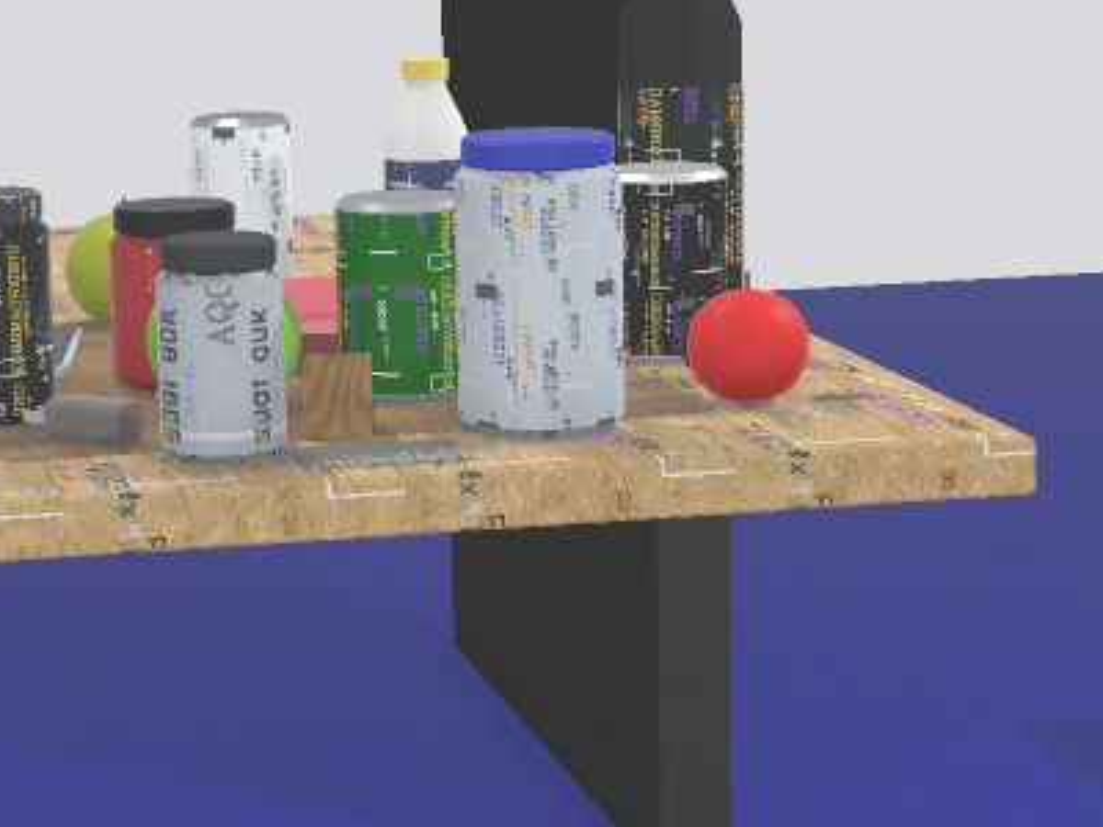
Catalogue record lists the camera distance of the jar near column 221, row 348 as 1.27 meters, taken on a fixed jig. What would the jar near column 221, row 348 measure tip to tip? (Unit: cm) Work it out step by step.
Depth ≈ 127.0 cm (as stated)
Endpoints: (217, 232), (224, 463)
Apparent span = √((224 - 217)² + (463 - 232)²) = 231 px
Focal length ≈ 3190 px
Real span = depth × apparent span / focal length = 127.0 × 231 / 3190 = 9.2 cm
